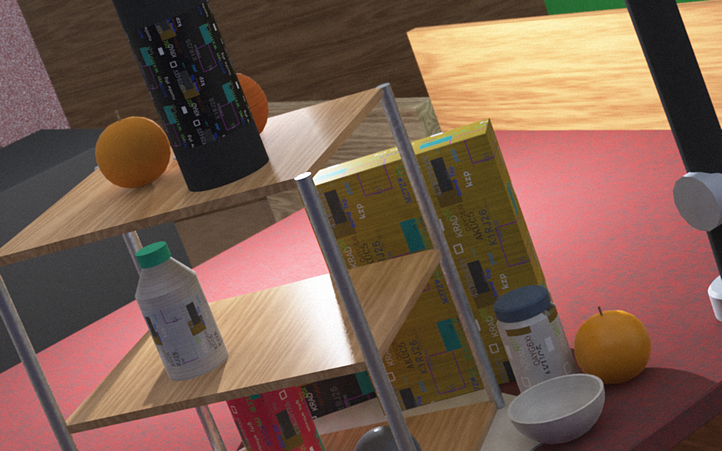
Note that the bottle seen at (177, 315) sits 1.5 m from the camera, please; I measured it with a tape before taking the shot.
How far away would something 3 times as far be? That comes to 4.5 m.
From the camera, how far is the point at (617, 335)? The camera is 1.59 m from the point at (617, 335).
